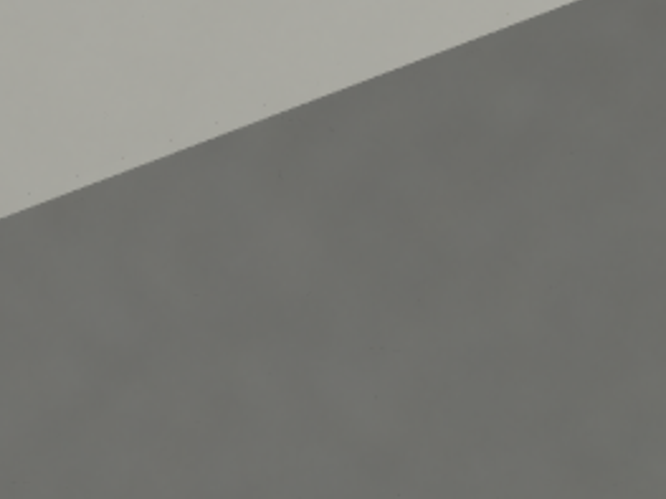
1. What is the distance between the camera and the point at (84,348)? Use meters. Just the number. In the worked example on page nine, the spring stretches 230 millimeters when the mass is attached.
0.855
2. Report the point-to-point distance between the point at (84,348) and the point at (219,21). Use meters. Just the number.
0.096
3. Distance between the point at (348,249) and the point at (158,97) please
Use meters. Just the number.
0.071
